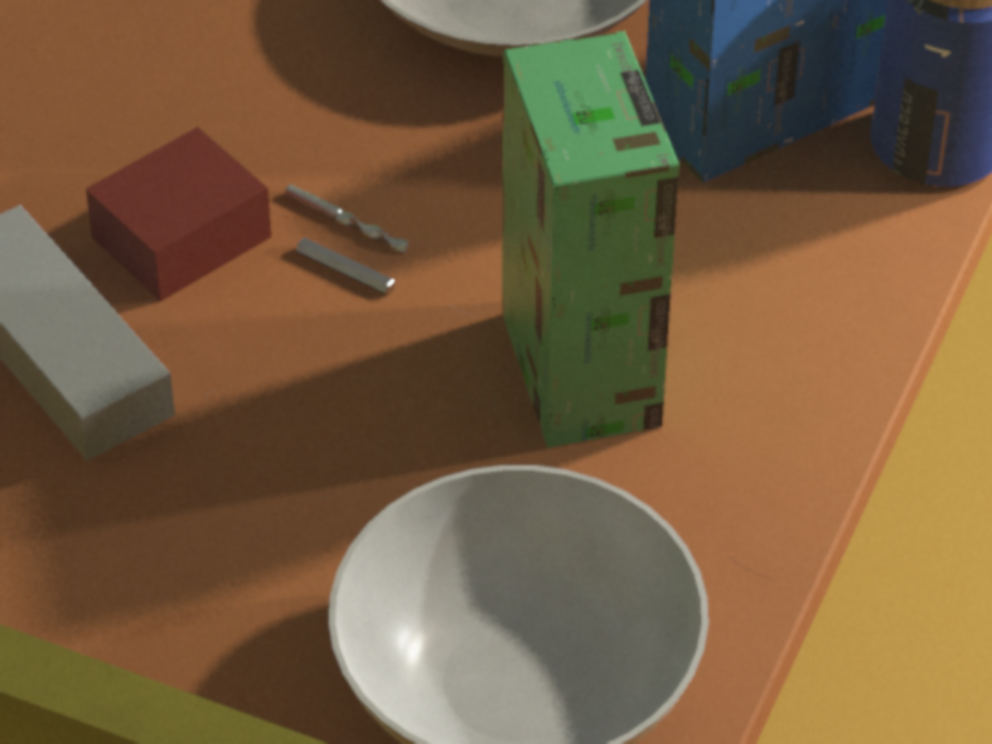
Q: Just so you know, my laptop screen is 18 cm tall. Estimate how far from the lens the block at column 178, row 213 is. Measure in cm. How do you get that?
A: True size ≈ 8.4 cm
Endpoints: (109, 253), (249, 172)
Apparent size = √((249 - 109)² + (253 - 172)²) = 162 px
Focal length ≈ 3130 px
Distance = focal length × true size / apparent size = 3130 × 8.4 / 162 = 162.3 cm
